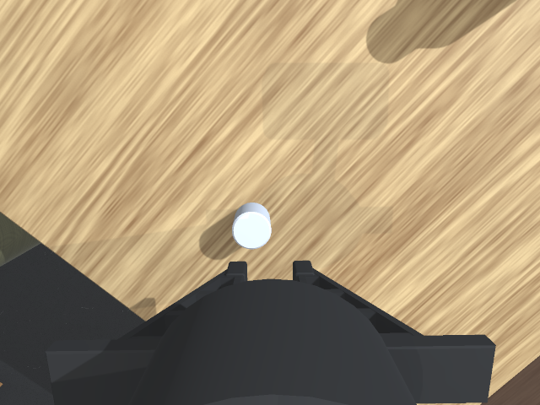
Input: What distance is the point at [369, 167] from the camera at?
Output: 0.262 metres.
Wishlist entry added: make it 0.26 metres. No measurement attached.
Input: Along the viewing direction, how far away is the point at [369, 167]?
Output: 0.262 metres.
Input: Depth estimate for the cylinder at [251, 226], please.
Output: 0.239 metres.
